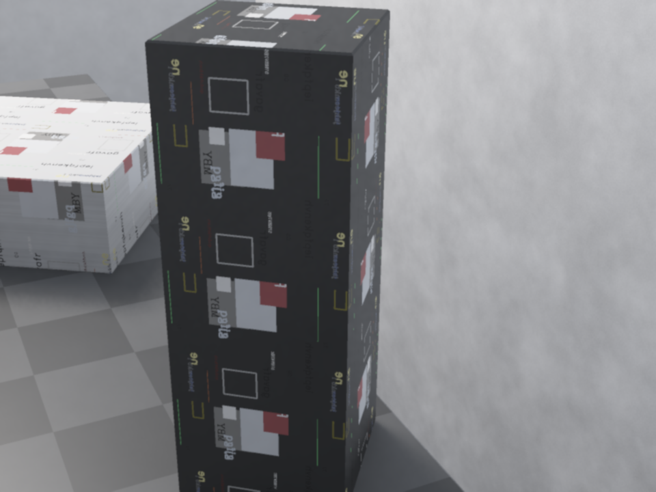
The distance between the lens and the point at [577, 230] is 24.6 inches.
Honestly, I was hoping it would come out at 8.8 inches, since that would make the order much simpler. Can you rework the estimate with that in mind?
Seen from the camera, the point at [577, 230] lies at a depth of 24.6 inches.
